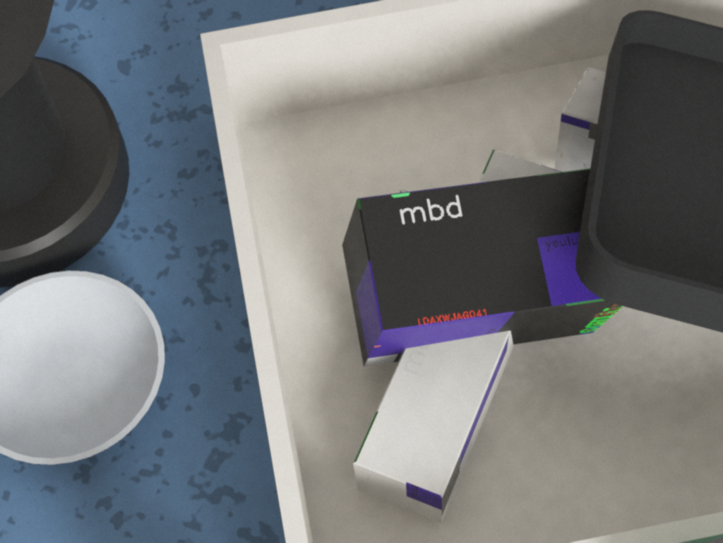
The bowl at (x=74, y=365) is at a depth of 67.9 centimeters.
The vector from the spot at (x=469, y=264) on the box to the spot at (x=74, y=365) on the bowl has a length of 21.4 centimeters.
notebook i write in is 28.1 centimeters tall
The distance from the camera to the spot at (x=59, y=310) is 68.5 centimeters.
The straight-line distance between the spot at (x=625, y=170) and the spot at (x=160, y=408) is 25.5 centimeters.
